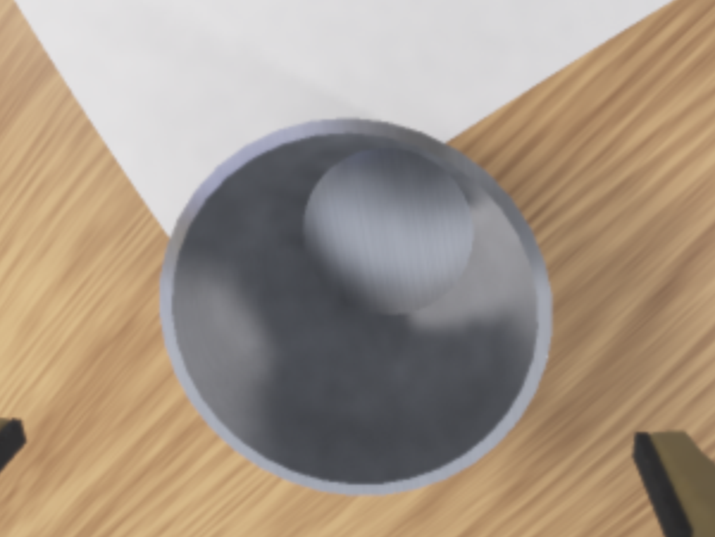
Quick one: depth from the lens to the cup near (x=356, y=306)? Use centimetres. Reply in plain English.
About 25.3 cm from the camera.
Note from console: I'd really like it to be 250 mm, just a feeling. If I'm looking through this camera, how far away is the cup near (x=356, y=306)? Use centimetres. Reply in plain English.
Looks like 25.3 cm.
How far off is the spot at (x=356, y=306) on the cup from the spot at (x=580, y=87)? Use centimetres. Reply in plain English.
About 9.9 cm, straight-line.
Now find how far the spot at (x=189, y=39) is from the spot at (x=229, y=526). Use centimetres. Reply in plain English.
Roughly 17.8 cm in a straight line.
